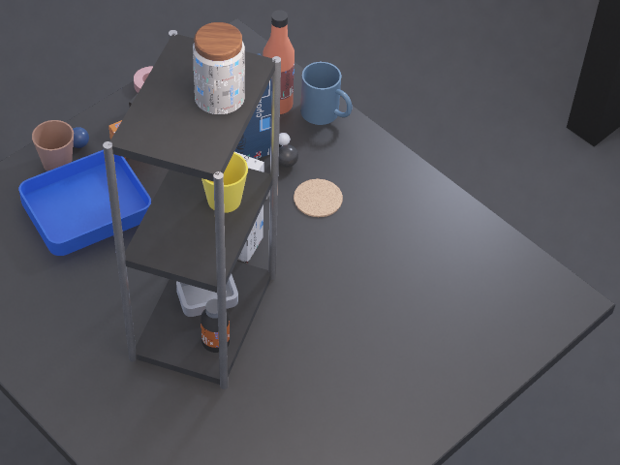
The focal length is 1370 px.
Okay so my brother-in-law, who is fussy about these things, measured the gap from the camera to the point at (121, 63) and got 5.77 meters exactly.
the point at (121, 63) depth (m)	5.77
